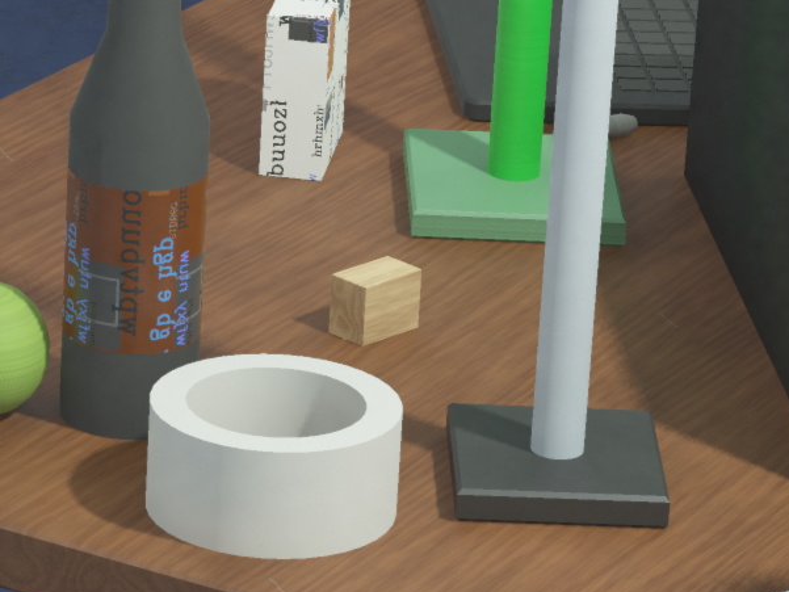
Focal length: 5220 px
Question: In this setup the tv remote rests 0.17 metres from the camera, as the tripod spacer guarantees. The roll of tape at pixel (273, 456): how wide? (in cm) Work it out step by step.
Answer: Distance from the camera ≈ 217.1 cm
Edges: (149, 451), (398, 462)
Size in the image = √((398 − 149)² + (462 − 451)²) = 249 px
Real size = distance from the camera × size in the image / focal length = 217.1 × 249 / 5220 = 10.4 cm
